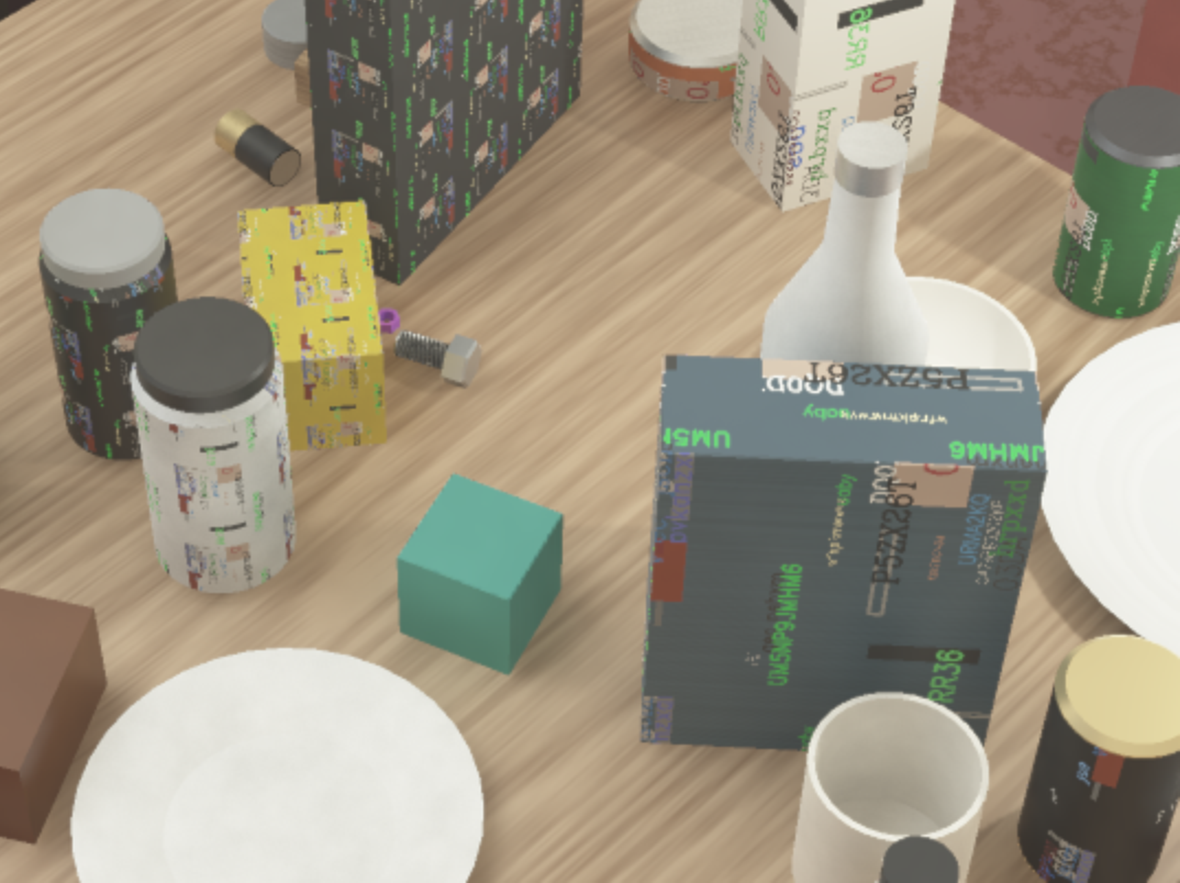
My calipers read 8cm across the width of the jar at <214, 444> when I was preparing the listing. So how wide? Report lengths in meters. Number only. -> 0.08
